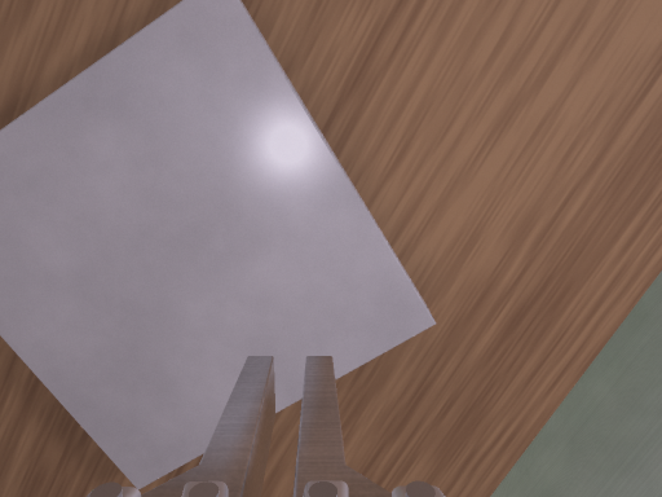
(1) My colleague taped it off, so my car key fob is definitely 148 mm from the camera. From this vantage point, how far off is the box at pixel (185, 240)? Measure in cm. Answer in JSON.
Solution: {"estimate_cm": 24.7}
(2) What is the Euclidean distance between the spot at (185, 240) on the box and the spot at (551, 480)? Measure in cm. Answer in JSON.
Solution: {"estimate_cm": 61.2}
